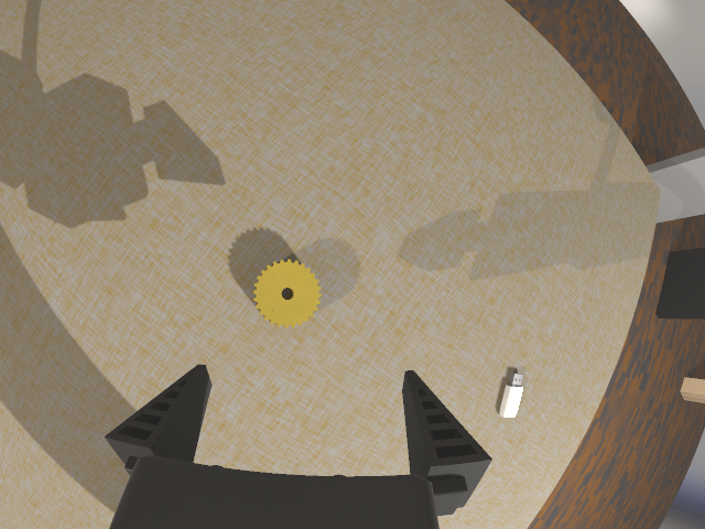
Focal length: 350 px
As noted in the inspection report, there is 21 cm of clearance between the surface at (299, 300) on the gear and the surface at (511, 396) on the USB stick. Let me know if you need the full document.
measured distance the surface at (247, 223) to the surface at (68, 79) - 21.9 cm
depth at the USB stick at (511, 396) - 27.8 cm
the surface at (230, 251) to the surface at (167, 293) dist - 5.4 cm
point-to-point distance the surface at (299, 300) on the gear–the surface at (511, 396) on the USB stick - 21 cm
